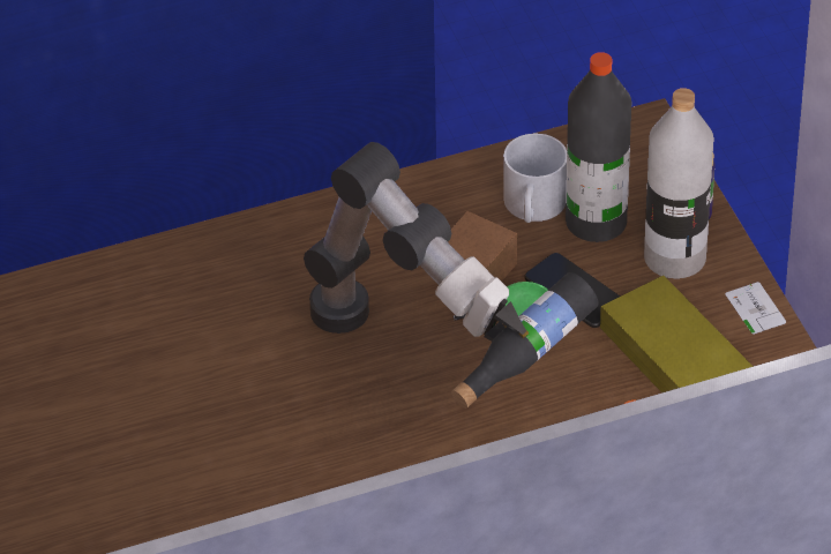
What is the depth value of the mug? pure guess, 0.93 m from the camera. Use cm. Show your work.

Real size ≈ 12.5 cm
Endpoints: (535, 134), (535, 221)
Size in pixels = 221 − 134 = 87 px
Focal length ≈ 3440 px
Depth = focal length × real size / size in pixels = 3440 × 12.5 / 87 = 494.3 cm
